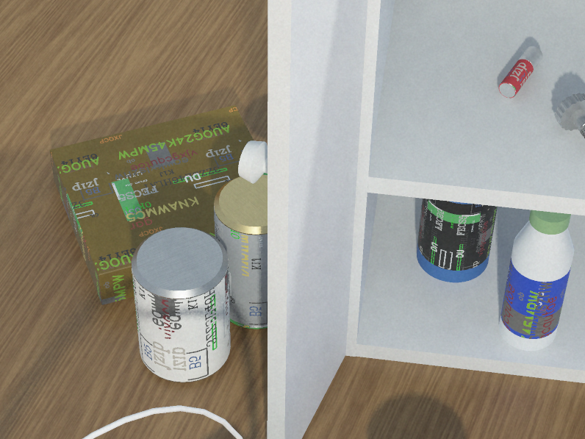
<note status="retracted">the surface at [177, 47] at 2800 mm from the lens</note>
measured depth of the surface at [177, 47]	1485 mm
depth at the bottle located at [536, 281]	1141 mm
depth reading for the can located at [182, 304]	1119 mm
